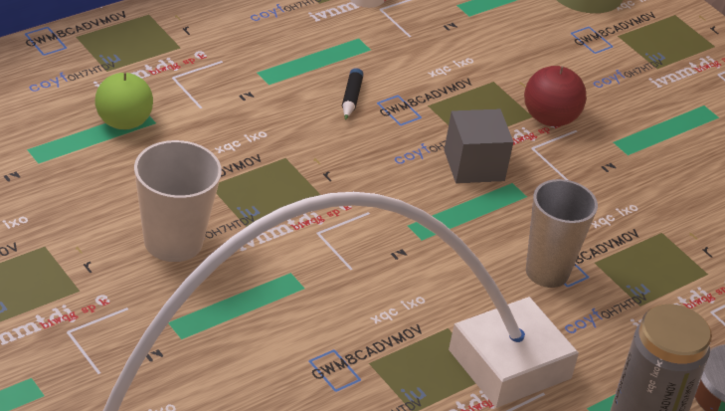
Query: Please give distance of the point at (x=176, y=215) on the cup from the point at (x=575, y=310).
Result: Roughly 0.42 m.
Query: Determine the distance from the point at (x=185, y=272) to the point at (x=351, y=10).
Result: Close to 0.51 m.
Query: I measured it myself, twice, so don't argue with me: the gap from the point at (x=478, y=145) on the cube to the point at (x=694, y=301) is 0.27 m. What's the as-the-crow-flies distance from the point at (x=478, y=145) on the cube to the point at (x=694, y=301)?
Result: 0.27 m, as you mentioned.
